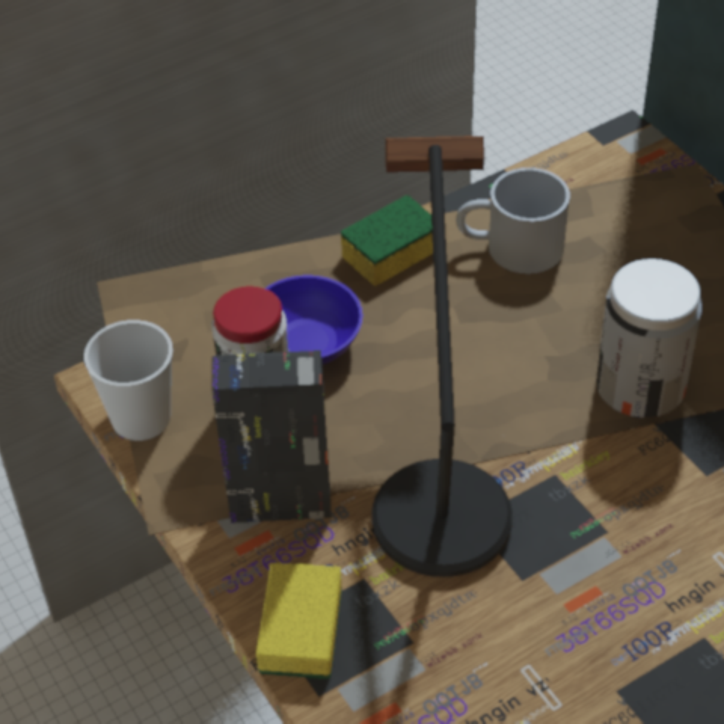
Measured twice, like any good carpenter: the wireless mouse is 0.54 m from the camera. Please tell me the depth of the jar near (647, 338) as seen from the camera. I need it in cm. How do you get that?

True size ≈ 15.6 cm
Endpoints: (635, 416), (661, 261)
Size in the image = √((661 − 635)² + (416 − 261)²) = 157 px
Focal length ≈ 1600 px
Depth = focal length × true size ÷ size in the image = 1600 × 15.6 ÷ 157 = 159.0 cm
